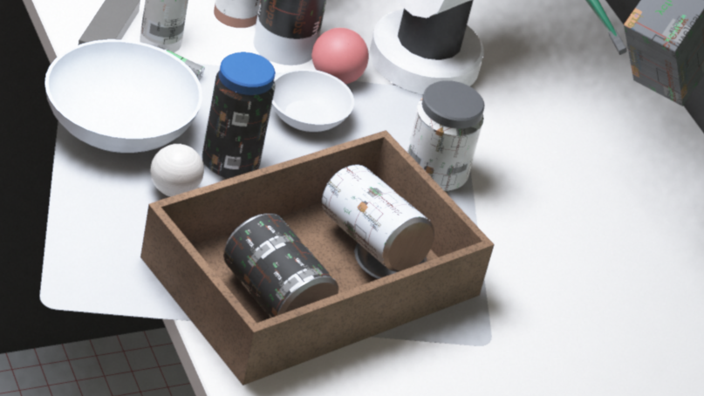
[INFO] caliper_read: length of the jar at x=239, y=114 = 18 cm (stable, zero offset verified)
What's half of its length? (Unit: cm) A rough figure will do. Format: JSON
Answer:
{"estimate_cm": 9}
